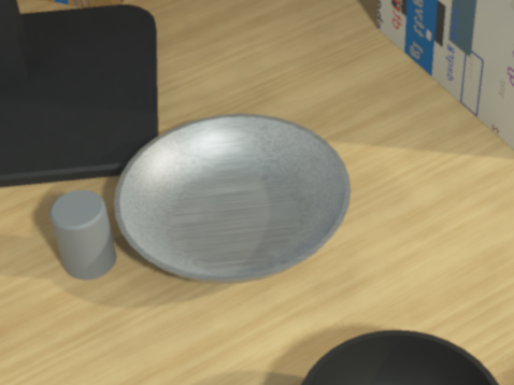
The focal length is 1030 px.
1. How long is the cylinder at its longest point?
1.9 inches
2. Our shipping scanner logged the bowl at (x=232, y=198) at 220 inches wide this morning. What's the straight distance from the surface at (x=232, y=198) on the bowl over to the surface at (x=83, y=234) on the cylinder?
3.8 inches
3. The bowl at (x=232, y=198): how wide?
220 inches can't be right. It looks like about 5 inches.
